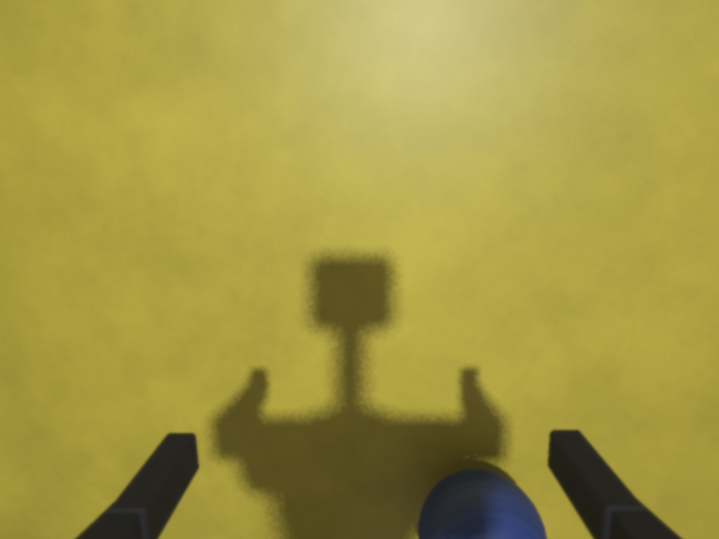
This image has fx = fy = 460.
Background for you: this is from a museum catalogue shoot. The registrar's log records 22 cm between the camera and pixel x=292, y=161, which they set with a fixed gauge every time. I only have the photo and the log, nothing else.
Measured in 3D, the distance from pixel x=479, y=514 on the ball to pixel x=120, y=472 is 21 cm.
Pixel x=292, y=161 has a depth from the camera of 22 cm.
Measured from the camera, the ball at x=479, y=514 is 21 cm away.
